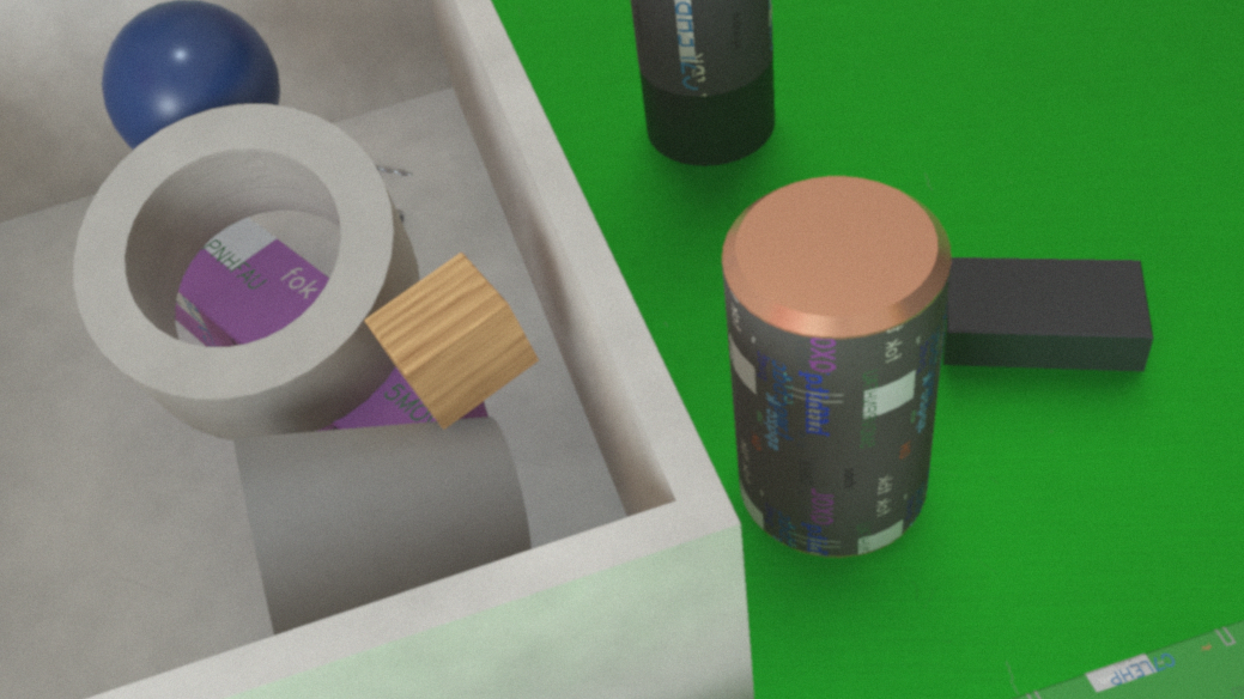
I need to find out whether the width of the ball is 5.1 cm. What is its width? Around 6.2 cm
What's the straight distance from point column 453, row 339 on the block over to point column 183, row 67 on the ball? Around 16.3 cm
